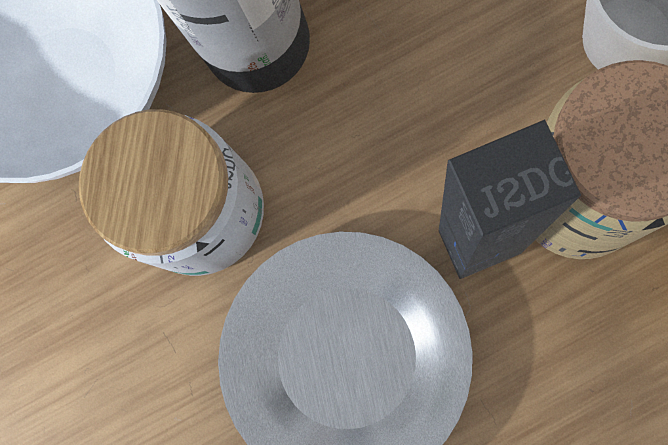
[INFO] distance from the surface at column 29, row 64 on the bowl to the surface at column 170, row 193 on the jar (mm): 204
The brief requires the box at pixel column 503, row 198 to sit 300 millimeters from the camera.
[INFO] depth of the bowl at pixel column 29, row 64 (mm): 524
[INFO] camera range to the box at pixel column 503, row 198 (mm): 297
